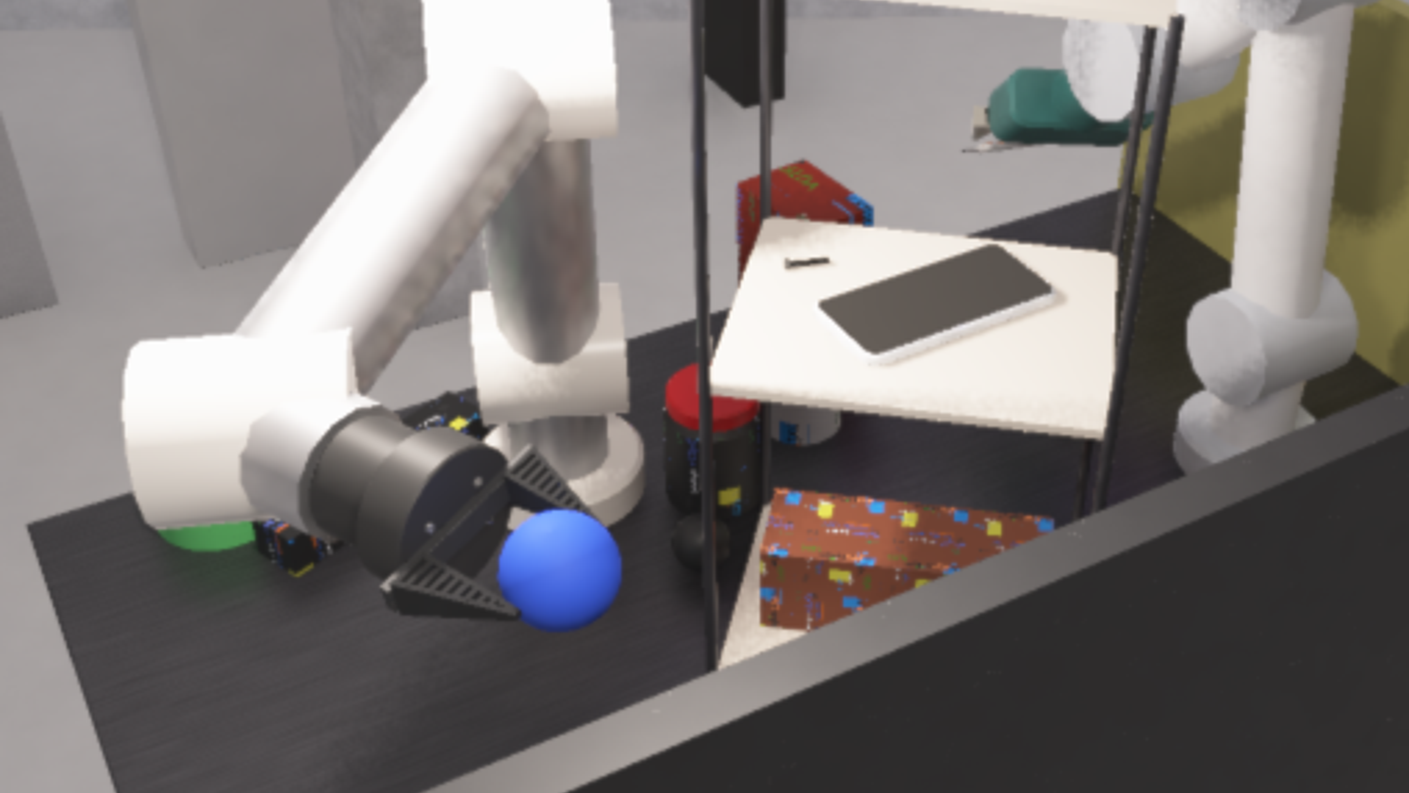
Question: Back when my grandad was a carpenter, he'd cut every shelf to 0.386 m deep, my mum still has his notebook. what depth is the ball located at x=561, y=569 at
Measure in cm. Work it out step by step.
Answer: True span: about 5.3 cm
Endpoints: (500, 571), (619, 571)
Span in pixels = 619 - 500 = 119 px
Focal length: about 1680 px
Depth = focal length * true span / span in pixels = 1680 * 5.3 / 119 = 74.8 cm
